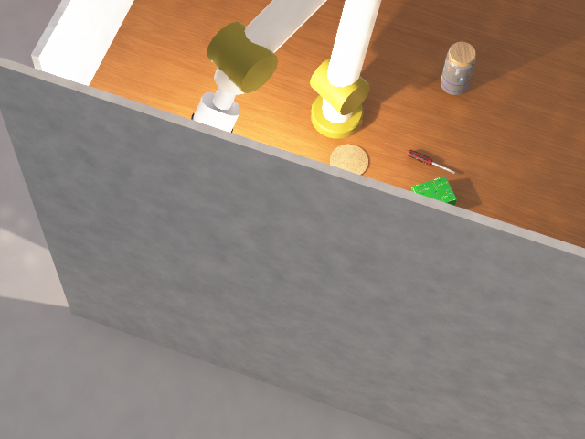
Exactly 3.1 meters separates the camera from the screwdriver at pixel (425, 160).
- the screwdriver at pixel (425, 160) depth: 3.1 meters
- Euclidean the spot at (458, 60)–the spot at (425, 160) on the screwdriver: 0.27 meters
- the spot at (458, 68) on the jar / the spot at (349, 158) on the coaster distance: 0.36 meters
